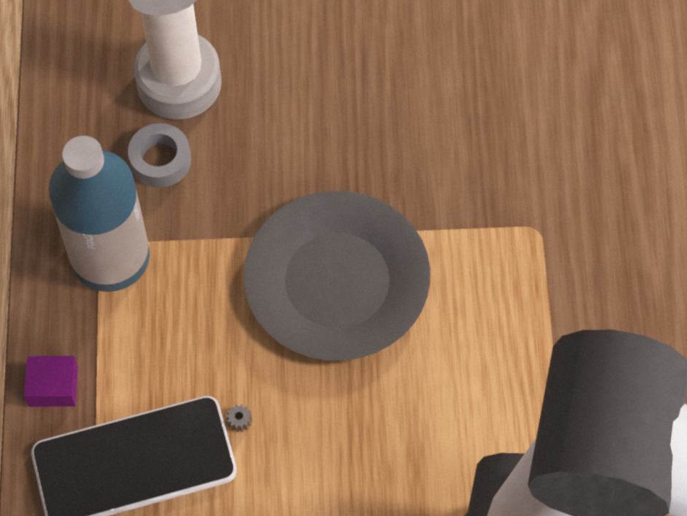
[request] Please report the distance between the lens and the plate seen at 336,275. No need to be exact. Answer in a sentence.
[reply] The camera is 1.6 metres from the plate seen at 336,275.
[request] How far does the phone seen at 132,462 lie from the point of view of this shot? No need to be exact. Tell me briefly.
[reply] About 1.5 metres from the camera.
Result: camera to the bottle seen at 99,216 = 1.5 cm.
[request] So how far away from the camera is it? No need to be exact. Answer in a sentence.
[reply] Roughly 1.5 metres. The 1.5 cm figure must have the wrong number or unit.
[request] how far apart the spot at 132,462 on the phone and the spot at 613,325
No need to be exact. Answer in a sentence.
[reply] I get 0.4 metres.
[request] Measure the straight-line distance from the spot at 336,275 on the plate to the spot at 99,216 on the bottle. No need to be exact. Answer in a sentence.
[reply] My estimate is 0.2 metres.
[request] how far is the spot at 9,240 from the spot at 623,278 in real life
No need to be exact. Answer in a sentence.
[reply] I get 1 metre.
